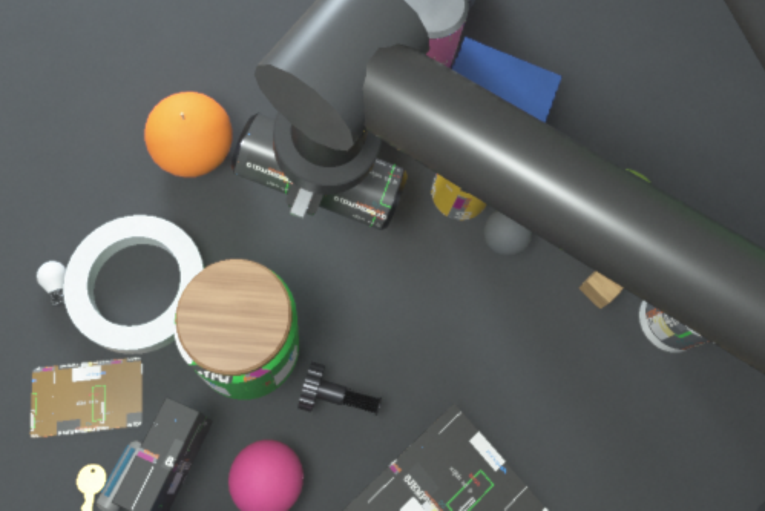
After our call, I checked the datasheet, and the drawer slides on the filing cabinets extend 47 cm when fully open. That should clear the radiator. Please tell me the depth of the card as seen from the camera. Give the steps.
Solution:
Actual size ≈ 8.6 cm
Edge pixels: (31, 403), (140, 391)
Size in the image = √((140 − 31)² + (403 − 391)²) = 110 px
Focal length ≈ 840 px
Distance = focal length × actual size ÷ size in the image = 840 × 8.6 ÷ 110 = 65.7 cm
